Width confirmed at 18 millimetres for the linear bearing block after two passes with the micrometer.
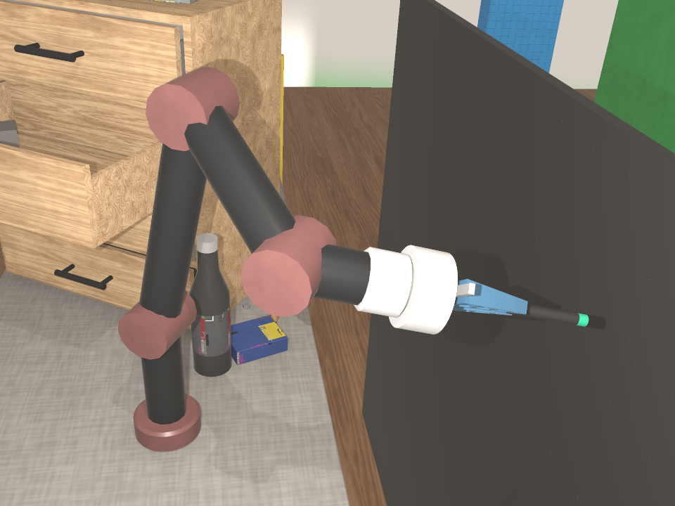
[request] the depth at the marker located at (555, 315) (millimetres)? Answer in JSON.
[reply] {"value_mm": 702}
